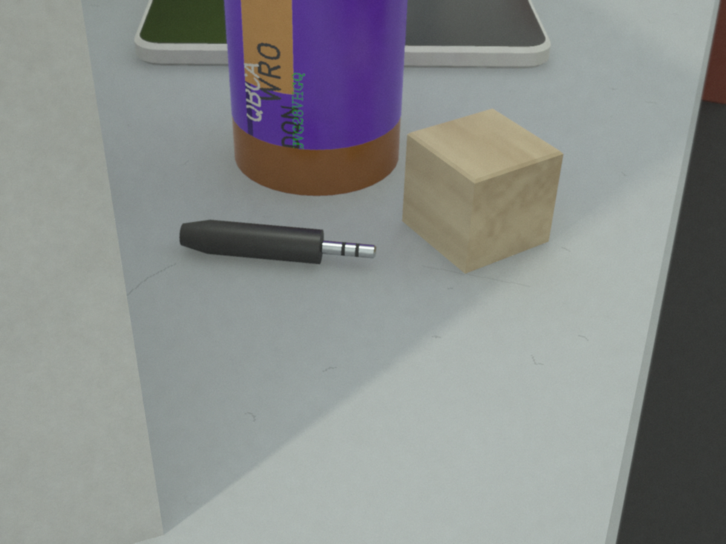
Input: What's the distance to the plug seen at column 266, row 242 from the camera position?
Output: 241 mm
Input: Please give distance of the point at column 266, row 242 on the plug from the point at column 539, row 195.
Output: 70 mm
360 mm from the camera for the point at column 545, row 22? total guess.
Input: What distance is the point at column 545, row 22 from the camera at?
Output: 380 mm
